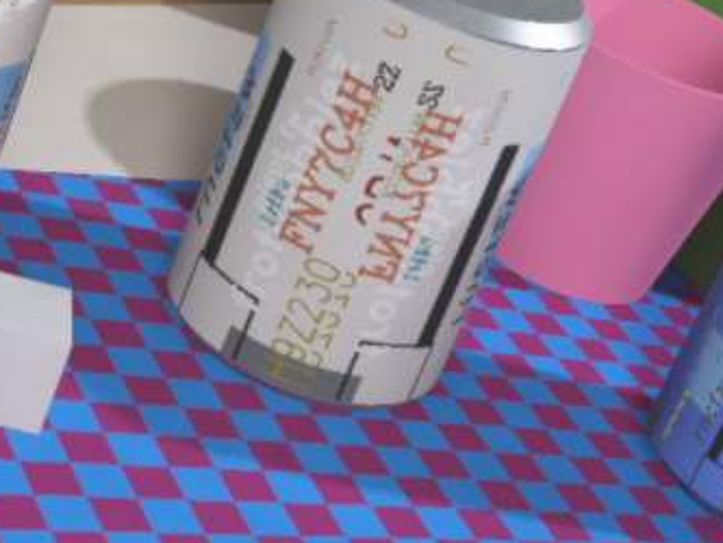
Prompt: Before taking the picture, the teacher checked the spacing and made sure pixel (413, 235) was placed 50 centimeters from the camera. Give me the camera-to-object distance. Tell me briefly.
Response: According to the information above, 50 centimeters.

